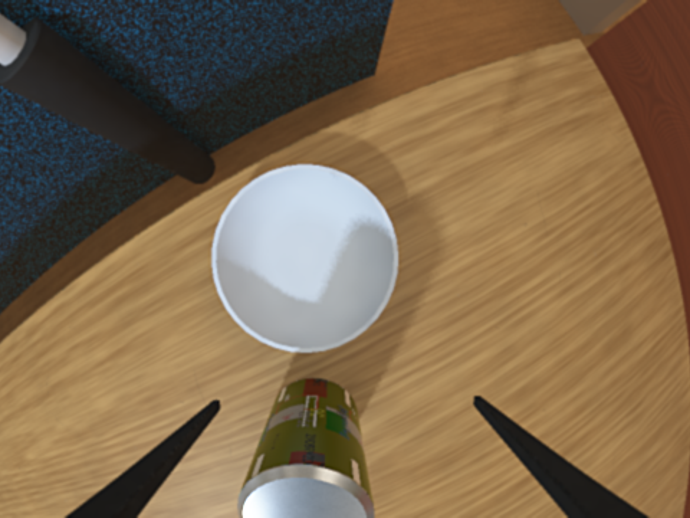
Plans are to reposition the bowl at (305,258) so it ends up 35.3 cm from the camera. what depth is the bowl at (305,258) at Roughly 24.4 cm.
